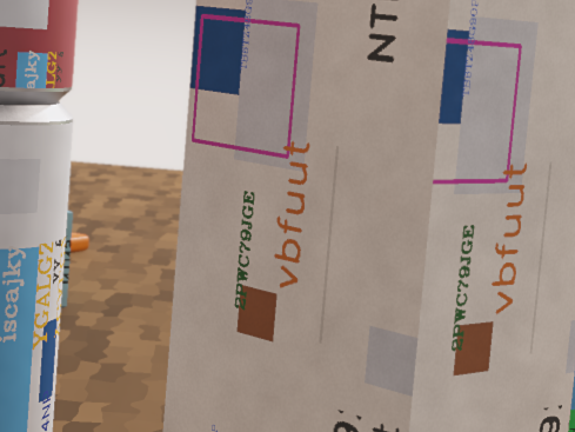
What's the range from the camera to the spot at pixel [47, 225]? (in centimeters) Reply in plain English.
The spot at pixel [47, 225] sits about 48.7 cm away.
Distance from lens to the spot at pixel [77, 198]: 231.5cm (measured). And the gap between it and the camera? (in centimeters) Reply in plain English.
Using the given value, 231.5 cm.
